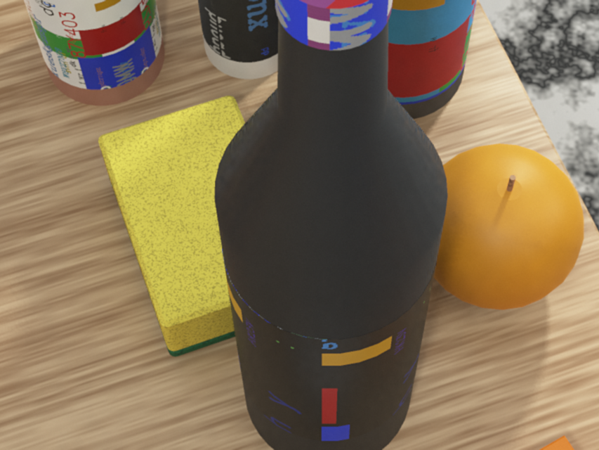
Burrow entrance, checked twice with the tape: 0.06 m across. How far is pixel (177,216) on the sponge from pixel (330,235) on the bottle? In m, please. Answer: 0.207
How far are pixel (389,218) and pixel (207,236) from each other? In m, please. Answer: 0.201
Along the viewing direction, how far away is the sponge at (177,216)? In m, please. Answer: 0.574
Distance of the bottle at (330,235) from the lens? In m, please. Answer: 0.377
